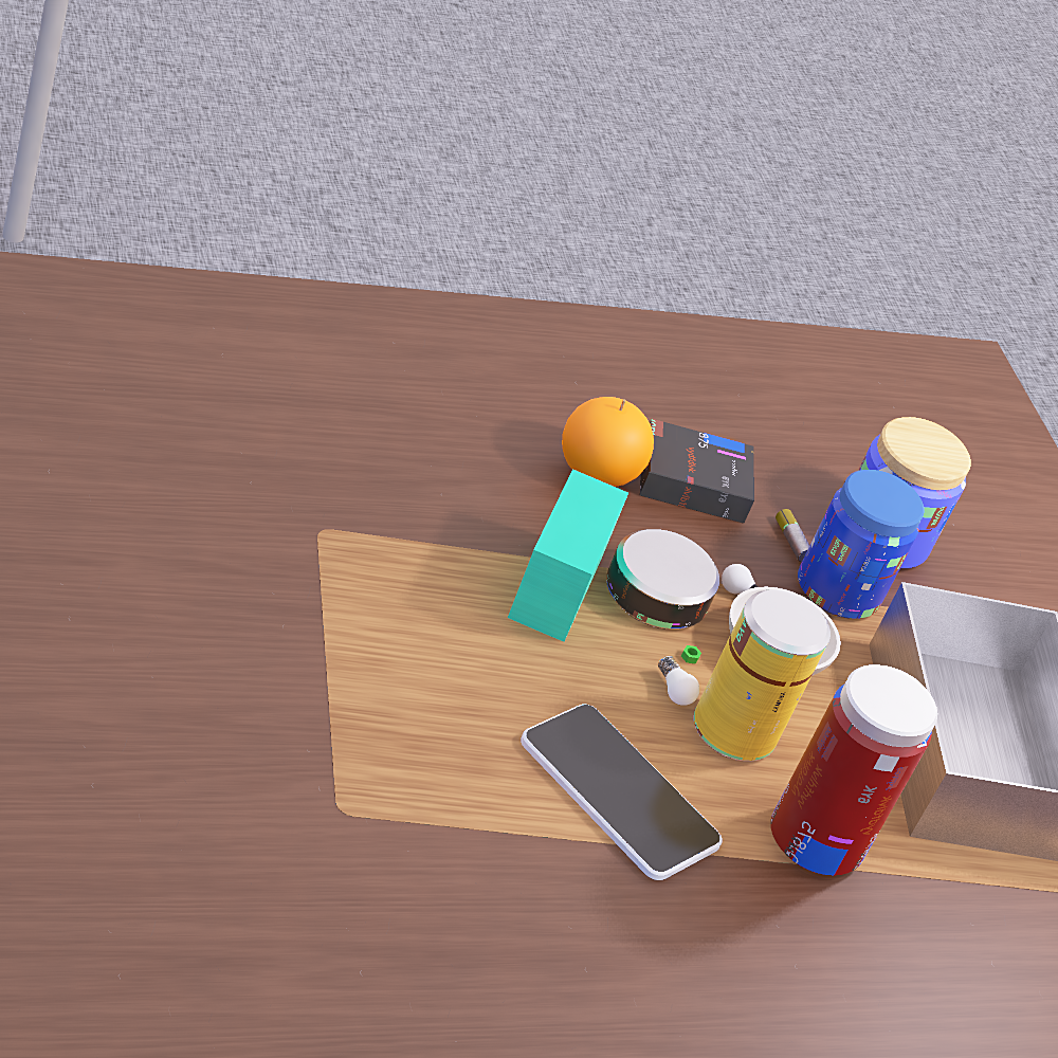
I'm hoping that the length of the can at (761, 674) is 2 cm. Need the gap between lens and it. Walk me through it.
Real size ≈ 13.2 cm
Opposite edges: (721, 753), (800, 596)
Apparent size = √((800 − 721)² + (753 − 596)²) = 176 px
Focal length ≈ 2460 px
Distance from the camera = focal length × real size ÷ apparent size = 2460 × 13.2 ÷ 176 = 184.5 cm
